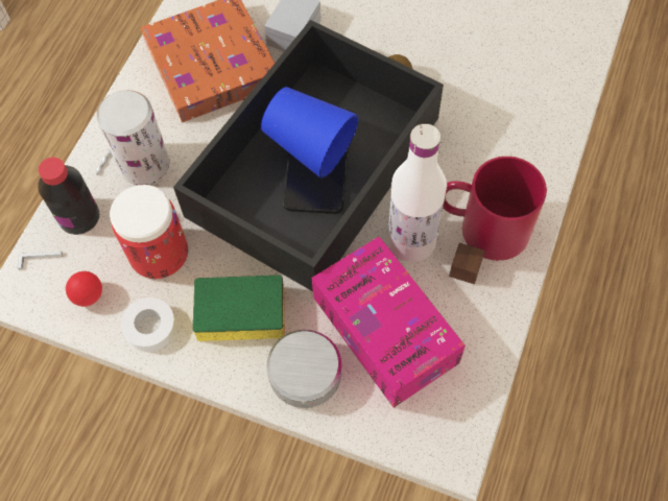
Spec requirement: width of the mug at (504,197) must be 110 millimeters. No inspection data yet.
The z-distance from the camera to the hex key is 1100 millimeters.
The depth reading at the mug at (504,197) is 1114 millimeters.
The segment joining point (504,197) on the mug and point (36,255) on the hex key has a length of 586 millimeters.
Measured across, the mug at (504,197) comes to 120 millimeters.
